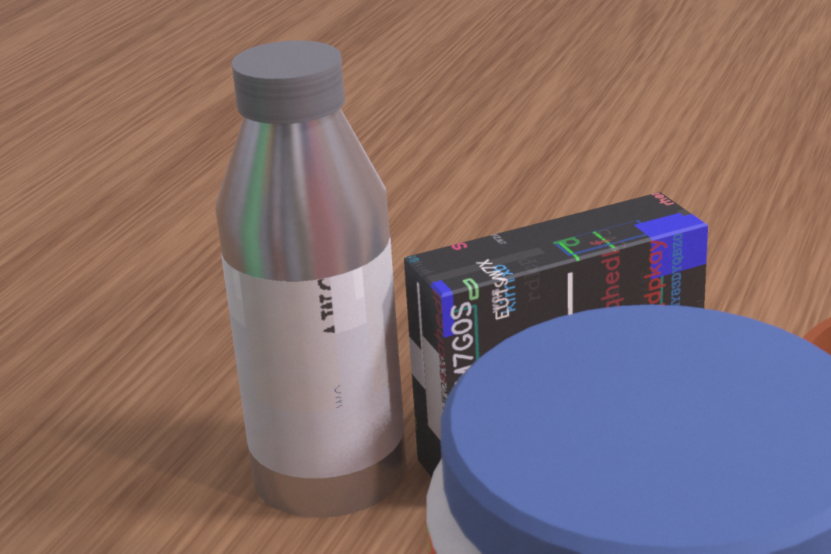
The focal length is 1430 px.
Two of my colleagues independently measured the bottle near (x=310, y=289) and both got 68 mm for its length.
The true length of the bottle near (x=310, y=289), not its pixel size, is 68 mm.
